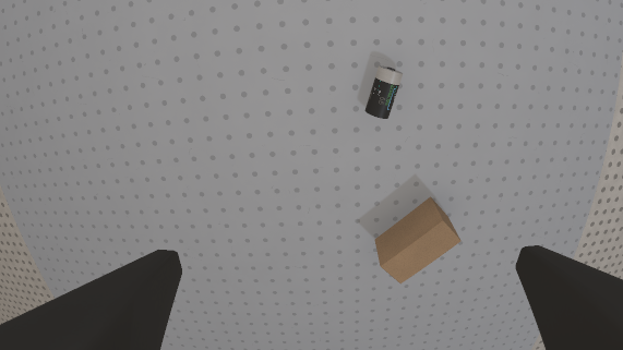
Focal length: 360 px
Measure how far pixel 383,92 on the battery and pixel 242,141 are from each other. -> around 6.5 in
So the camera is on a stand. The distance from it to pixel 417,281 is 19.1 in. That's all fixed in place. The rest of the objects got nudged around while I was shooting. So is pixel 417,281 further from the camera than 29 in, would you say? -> no
